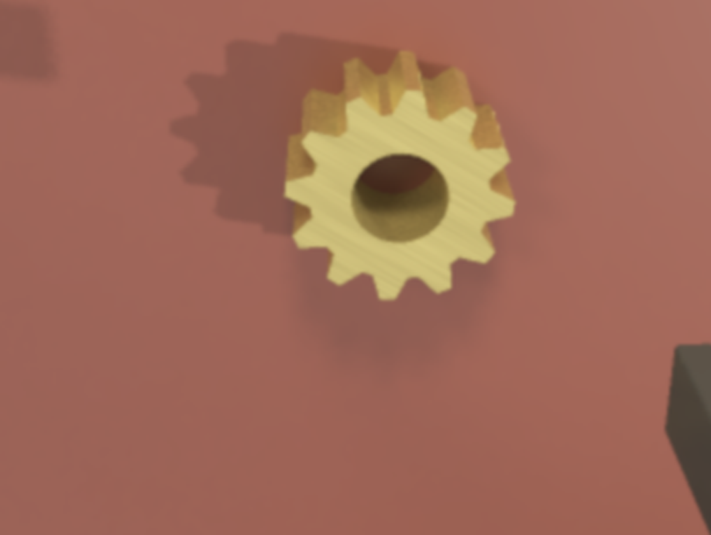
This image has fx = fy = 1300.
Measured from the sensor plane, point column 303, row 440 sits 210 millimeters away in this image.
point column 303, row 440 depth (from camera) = 210 millimeters
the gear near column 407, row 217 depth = 183 millimeters
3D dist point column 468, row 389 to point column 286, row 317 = 31 millimeters
